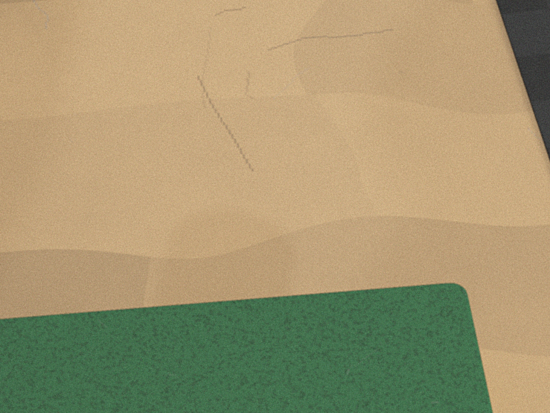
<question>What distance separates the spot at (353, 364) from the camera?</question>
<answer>About 0.46 m.</answer>
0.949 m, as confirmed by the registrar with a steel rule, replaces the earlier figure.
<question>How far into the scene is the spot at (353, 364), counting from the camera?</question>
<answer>0.949 m.</answer>
